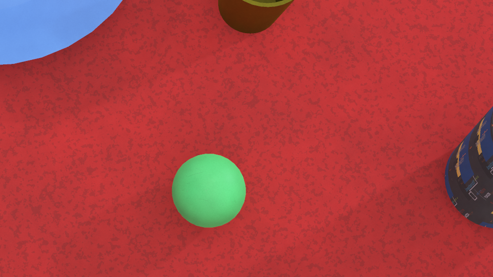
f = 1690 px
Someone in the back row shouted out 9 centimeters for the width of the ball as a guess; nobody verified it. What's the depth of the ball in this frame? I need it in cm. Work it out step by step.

True span ≈ 5.2 cm
Edges: (173, 199), (244, 181)
Apparent span = √((244 − 173)² + (199 − 181)²) = 73 px
Distance = focal length × true span ÷ apparent span = 1690 × 5.2 ÷ 73 = 120.4 cm
